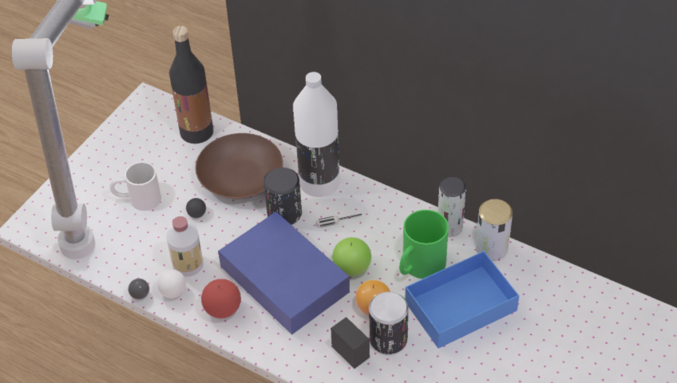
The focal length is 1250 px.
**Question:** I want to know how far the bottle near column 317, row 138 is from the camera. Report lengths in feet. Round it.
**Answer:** Approximately 8 feet.

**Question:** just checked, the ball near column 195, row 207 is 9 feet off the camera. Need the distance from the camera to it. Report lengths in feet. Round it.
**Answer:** 9 feet.

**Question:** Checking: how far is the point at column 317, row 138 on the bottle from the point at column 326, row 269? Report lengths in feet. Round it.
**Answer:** Approximately 1 foot.

